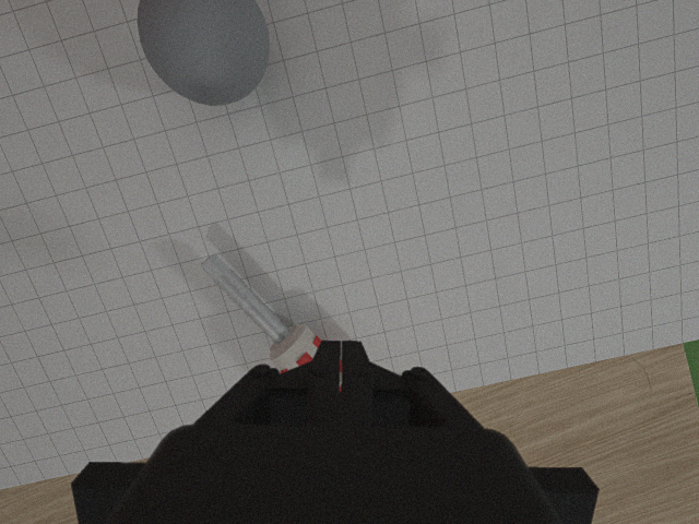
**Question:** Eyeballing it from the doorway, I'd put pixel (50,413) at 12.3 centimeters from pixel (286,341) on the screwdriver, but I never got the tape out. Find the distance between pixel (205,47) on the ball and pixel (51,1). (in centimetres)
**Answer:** Around 9.6 centimeters.

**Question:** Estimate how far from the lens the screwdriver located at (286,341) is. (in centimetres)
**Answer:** Around 17.5 centimeters.

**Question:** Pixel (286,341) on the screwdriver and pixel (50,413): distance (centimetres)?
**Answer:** Around 15 centimeters.

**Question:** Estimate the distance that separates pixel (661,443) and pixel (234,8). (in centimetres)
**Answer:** Around 30.4 centimeters.

